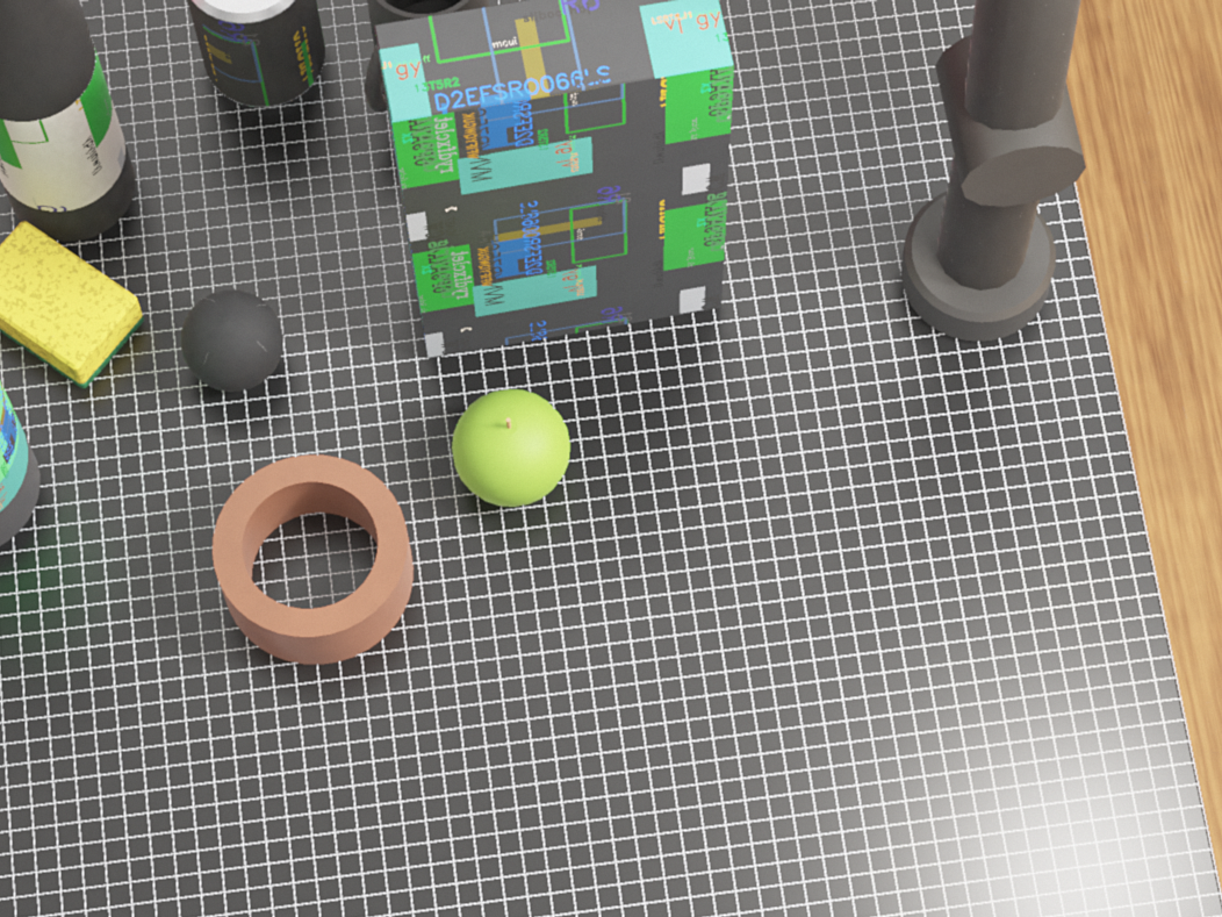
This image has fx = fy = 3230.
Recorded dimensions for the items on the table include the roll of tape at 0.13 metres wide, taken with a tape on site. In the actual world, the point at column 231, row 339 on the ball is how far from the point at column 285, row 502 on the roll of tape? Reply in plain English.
Going straight from the point at column 231, row 339 on the ball to the point at column 285, row 502 on the roll of tape covers 0.12 metres.
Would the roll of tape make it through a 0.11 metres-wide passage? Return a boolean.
false
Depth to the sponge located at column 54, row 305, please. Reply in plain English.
The camera is separated from the sponge located at column 54, row 305 by 2.28 metres.
